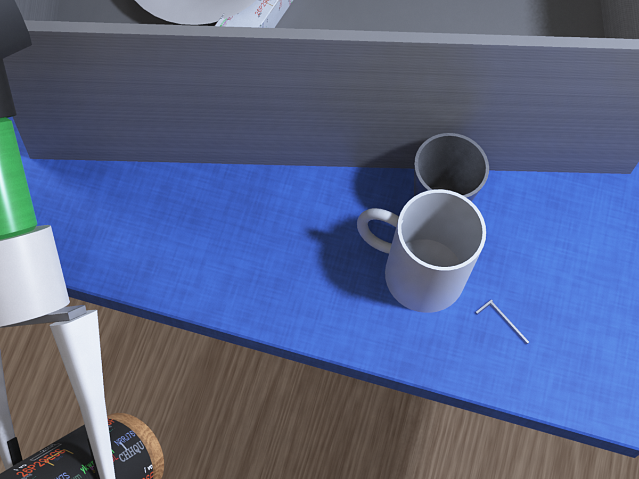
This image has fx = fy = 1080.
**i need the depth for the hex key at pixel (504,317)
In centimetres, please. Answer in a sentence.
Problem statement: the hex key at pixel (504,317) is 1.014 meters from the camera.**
I'll go with the given 101.4 cm.

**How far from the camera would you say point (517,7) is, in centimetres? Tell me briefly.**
115.9 cm.

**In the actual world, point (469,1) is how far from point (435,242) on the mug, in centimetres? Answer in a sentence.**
It comes to 28.9 cm.

